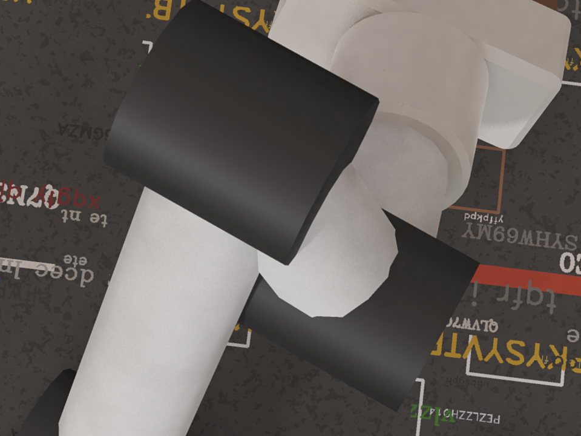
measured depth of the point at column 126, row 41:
104 cm
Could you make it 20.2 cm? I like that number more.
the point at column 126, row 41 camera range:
104 cm
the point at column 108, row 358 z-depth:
71.9 cm
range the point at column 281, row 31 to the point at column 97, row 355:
18 cm
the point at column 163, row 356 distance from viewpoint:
70.3 cm
